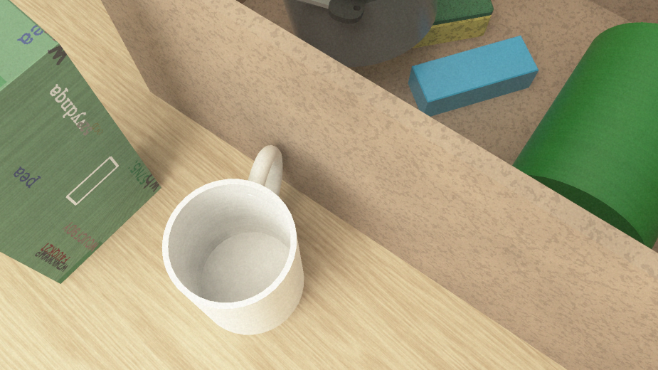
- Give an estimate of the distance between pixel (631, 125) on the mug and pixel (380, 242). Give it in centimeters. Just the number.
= 16.3
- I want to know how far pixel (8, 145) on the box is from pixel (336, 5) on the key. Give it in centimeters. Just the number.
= 18.1
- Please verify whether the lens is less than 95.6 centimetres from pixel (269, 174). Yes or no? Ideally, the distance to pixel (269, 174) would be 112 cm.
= yes
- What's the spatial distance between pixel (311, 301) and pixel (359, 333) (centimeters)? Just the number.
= 3.6
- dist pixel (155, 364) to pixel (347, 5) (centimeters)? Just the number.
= 24.2
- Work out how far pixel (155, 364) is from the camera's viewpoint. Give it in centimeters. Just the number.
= 38.1
